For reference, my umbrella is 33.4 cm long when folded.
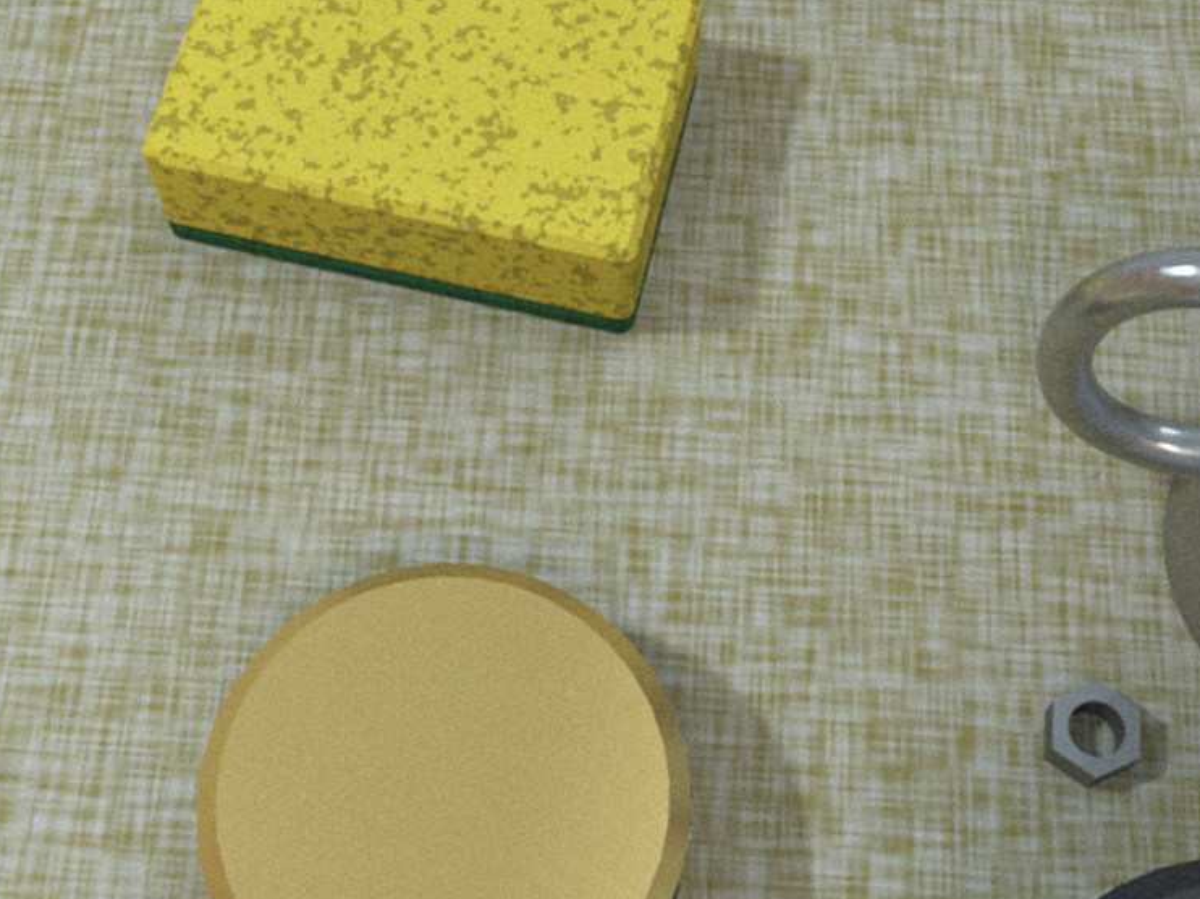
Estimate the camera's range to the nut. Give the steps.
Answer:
Real size ≈ 1.8 cm
Edges: (1050, 706), (1134, 763)
Size in pixels = √((1134 − 1050)² + (763 − 706)²) = 102 px
Focal length ≈ 2060 px
Depth = focal length × real size ÷ size in pixels = 2060 × 1.8 ÷ 102 = 36.4 cm
